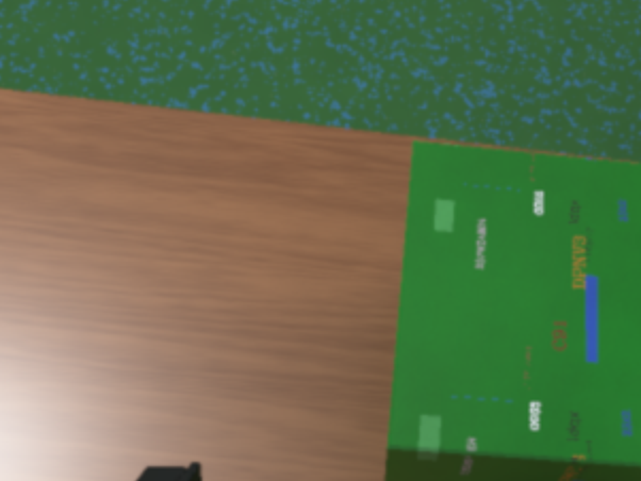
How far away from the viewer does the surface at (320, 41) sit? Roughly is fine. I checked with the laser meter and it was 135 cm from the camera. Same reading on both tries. 135 cm.
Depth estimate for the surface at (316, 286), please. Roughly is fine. 37 cm.
